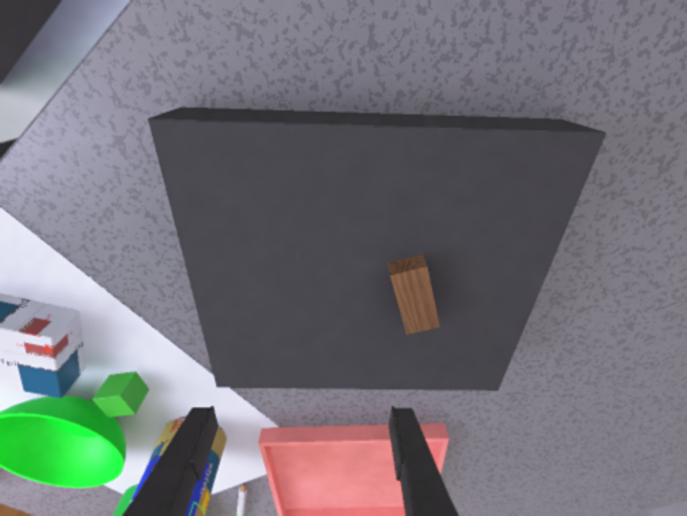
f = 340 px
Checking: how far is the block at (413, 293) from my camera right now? 20.1cm
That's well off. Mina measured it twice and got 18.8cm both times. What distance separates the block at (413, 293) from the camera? 18.8cm
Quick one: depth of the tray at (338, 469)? 37.7cm
